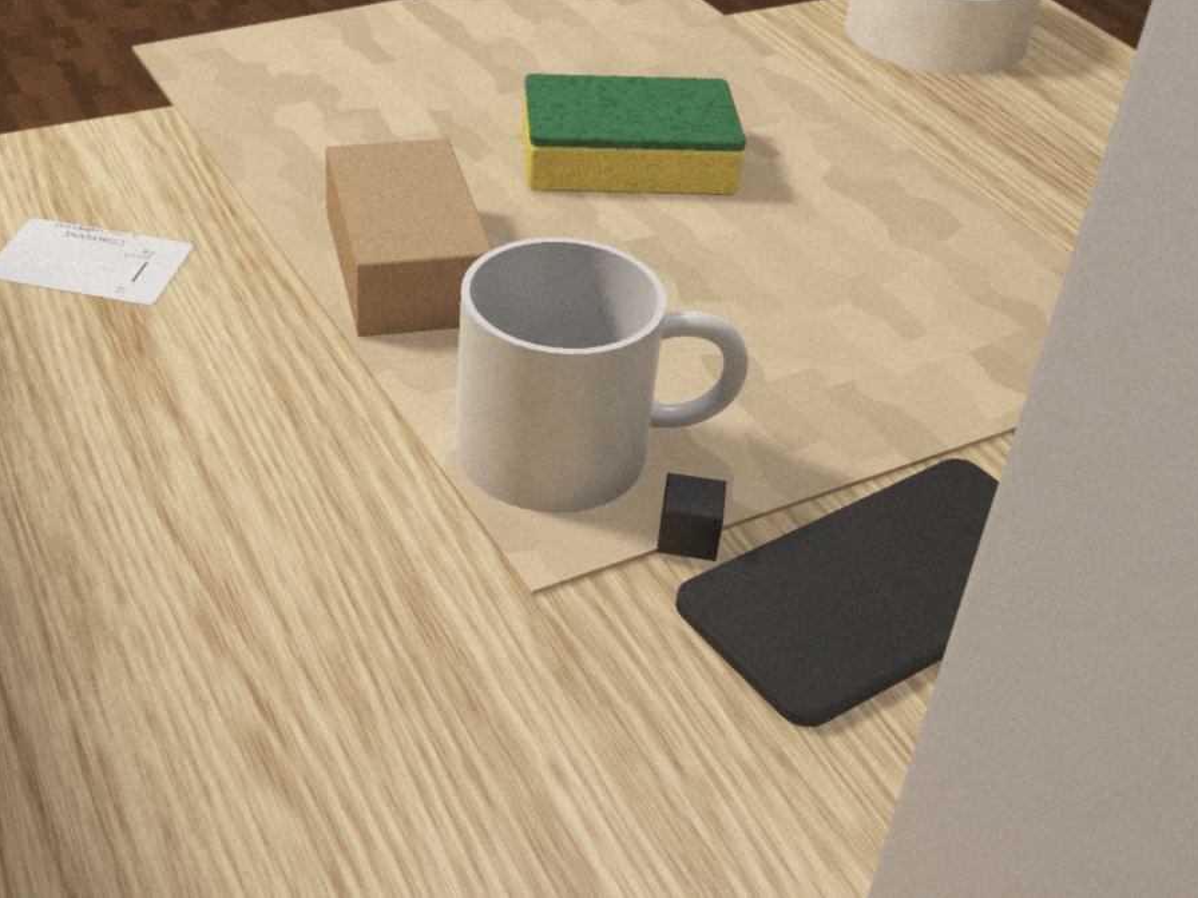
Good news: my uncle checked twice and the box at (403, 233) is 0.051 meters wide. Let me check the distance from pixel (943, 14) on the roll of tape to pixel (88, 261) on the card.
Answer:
0.387 meters
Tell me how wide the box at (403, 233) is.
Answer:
0.051 meters
